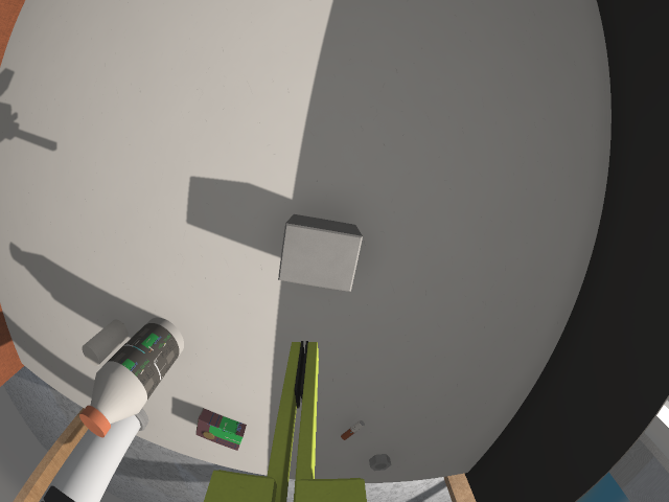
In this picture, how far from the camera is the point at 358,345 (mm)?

approximately 299 mm

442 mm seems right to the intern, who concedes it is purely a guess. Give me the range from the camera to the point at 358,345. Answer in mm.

approximately 299 mm

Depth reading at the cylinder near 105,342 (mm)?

approximately 242 mm

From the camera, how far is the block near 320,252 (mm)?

approximately 210 mm

